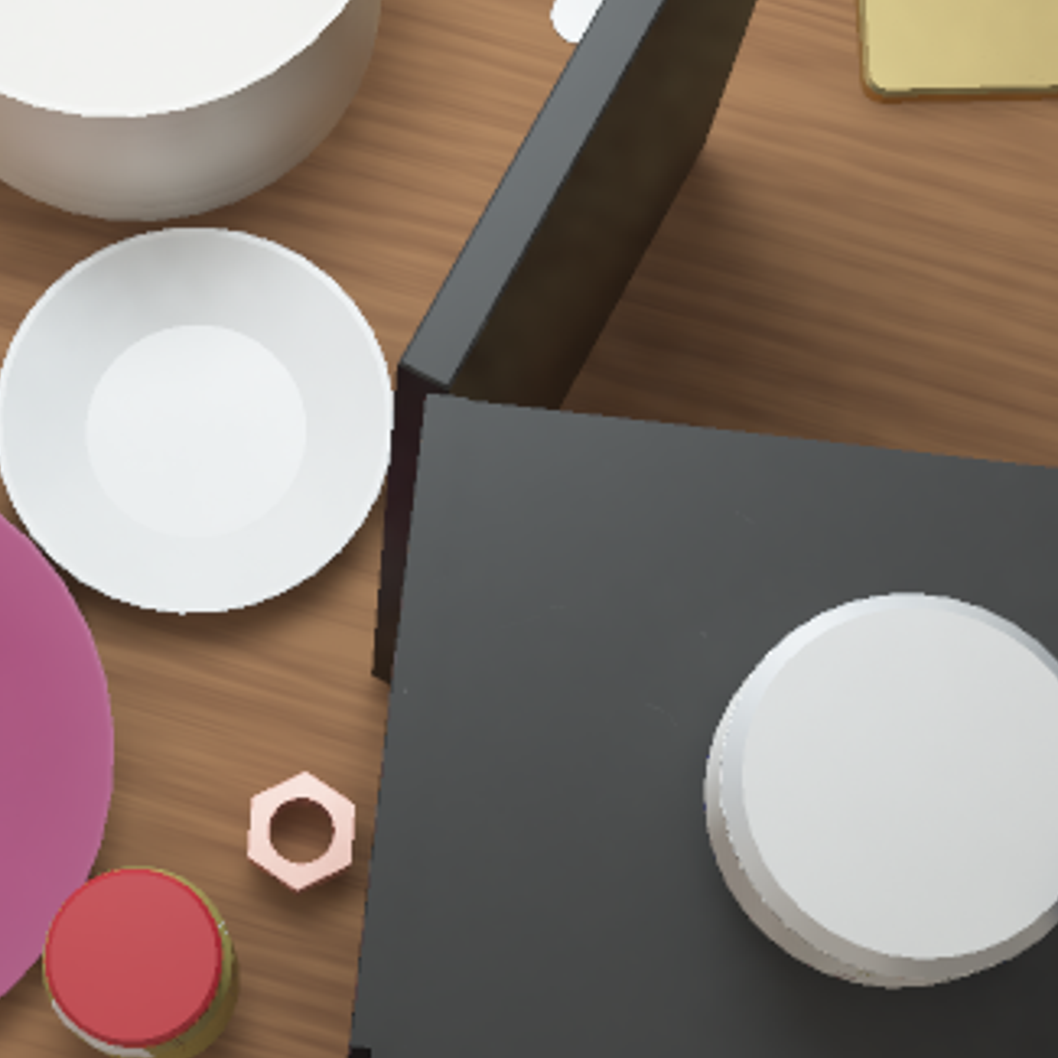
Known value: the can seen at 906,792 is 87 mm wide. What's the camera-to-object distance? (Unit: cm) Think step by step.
True size = 8.7 cm, as given
Edges: (765, 935), (1046, 654)
Size in the image = √((1046 - 765)² + (935 - 654)²) = 397 px
Focal length ≈ 2710 px
Depth = focal length · true size / size in the image = 2710 · 8.7 / 397 = 59.4 cm
